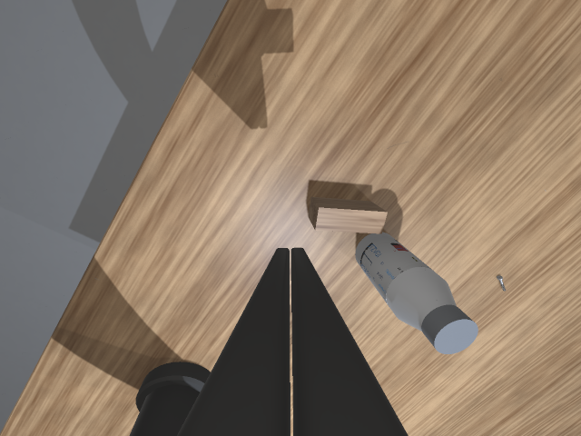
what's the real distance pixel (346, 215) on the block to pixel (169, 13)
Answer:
43.9 inches
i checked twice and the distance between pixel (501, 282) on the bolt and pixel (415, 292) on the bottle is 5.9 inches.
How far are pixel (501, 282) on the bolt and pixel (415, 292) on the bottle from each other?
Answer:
5.9 inches
